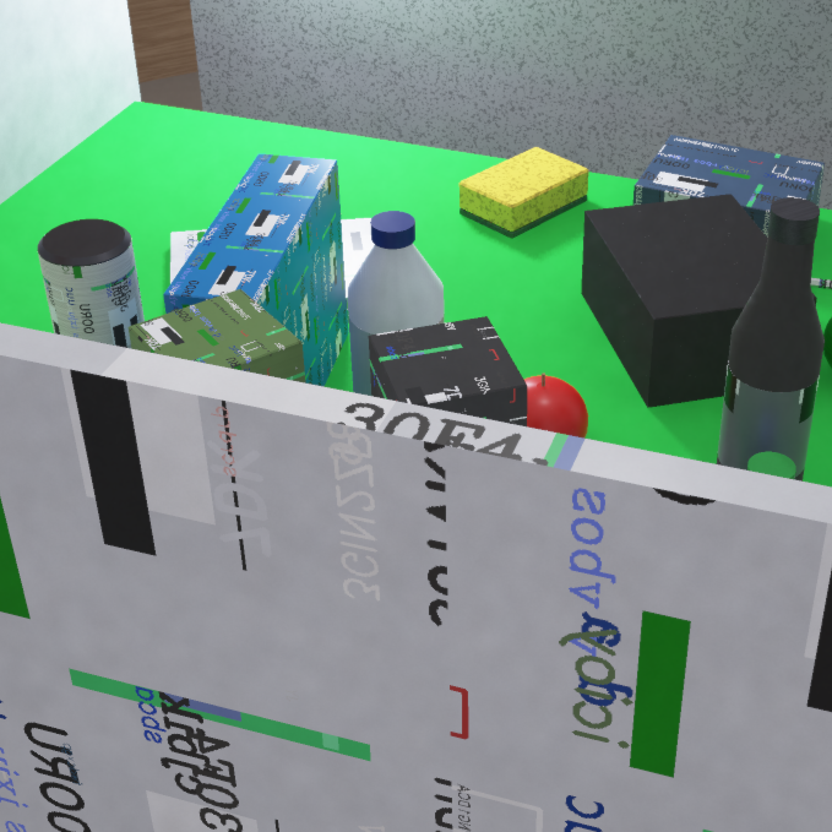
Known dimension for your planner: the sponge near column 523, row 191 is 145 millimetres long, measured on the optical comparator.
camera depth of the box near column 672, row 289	1363 millimetres.
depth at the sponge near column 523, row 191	1640 millimetres.
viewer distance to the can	1293 millimetres.
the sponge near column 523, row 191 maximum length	145 millimetres.
